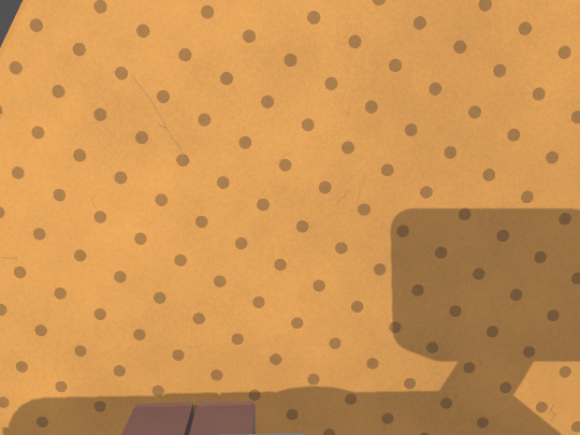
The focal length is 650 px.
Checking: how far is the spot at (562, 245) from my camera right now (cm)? about 17 cm
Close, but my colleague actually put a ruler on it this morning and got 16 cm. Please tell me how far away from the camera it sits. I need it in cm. 16 cm
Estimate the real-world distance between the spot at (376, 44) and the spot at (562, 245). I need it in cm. about 6.7 cm
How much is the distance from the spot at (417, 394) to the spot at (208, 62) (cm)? about 9.7 cm
